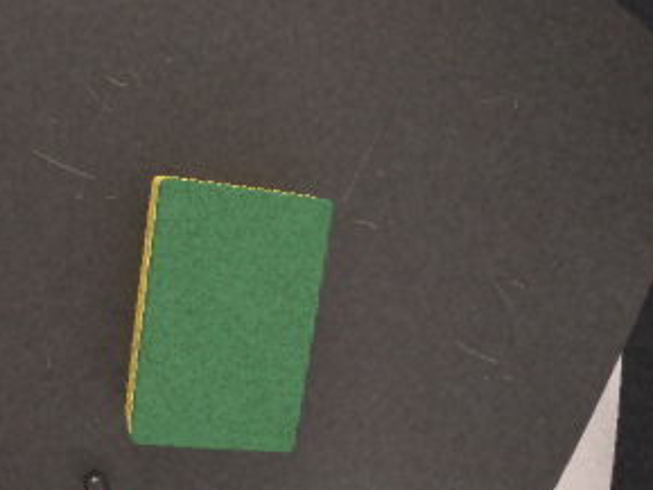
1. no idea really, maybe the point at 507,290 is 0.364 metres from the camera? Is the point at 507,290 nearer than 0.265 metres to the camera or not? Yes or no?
No
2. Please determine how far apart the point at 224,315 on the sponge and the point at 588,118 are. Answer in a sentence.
The Euclidean distance from the point at 224,315 on the sponge to the point at 588,118 measures 0.197 metres.
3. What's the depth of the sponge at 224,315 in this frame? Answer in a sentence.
The distance between the lens and the sponge at 224,315 is 0.251 metres.
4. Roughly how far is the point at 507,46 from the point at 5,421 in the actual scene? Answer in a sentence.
The straight-line distance between the point at 507,46 and the point at 5,421 is 0.263 metres.
